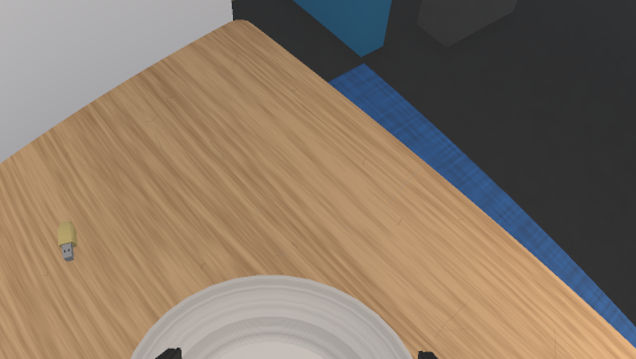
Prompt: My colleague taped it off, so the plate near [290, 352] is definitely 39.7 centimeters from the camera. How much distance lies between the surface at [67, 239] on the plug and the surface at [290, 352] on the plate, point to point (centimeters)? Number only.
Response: 24

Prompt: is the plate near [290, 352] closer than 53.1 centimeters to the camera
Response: yep

